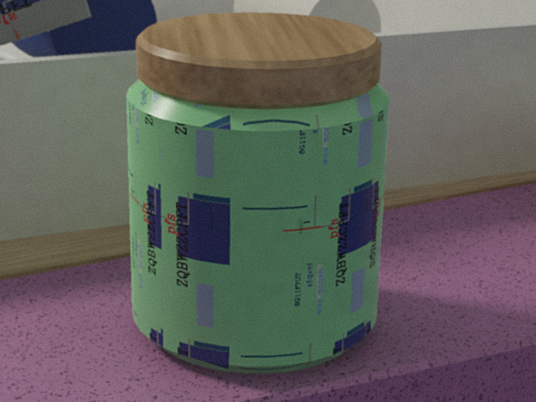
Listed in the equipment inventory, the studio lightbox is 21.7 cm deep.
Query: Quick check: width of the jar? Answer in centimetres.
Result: 8.4 cm
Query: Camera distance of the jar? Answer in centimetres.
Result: 33.4 cm
